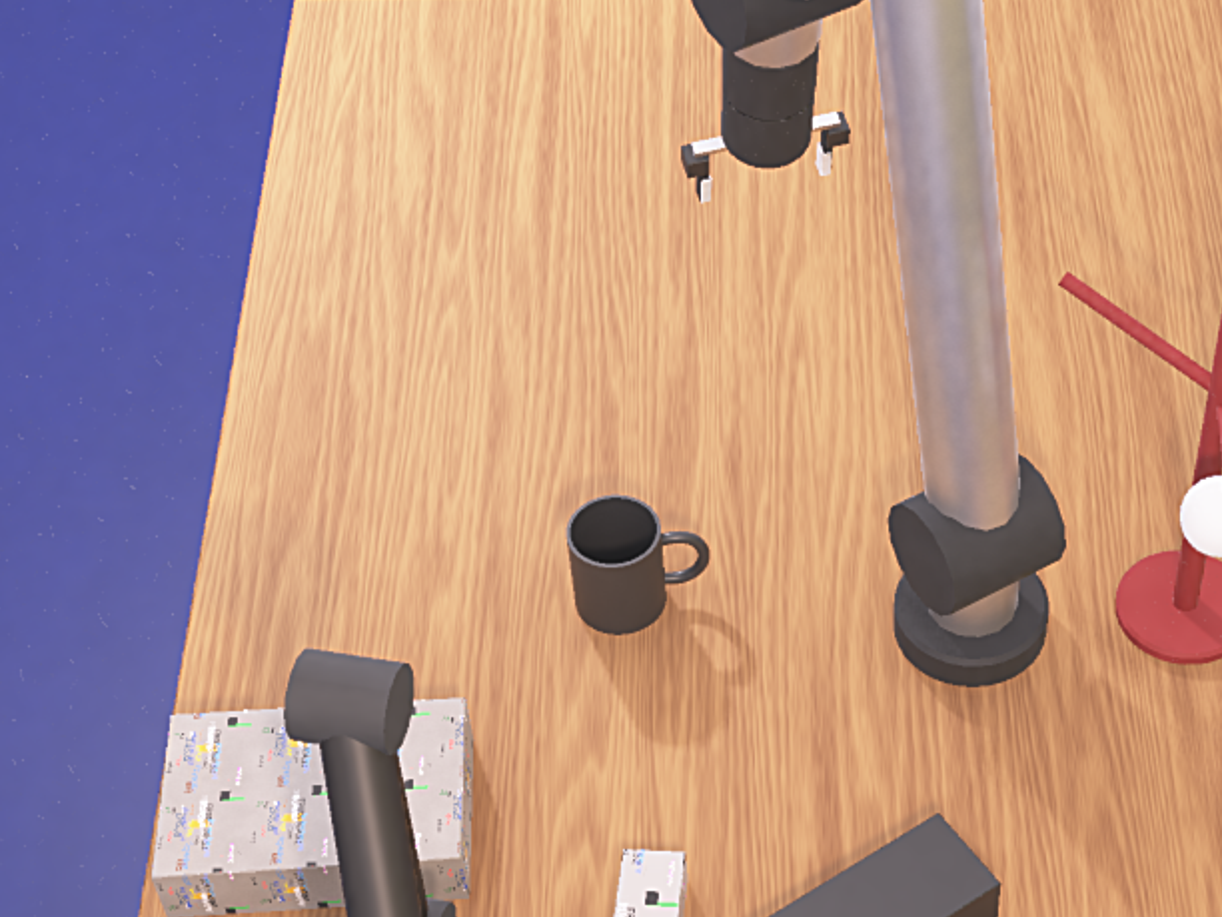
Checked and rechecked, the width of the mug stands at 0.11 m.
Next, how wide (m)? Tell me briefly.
0.11 m wide.
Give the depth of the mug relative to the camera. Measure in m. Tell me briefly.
2.11 m from the camera.
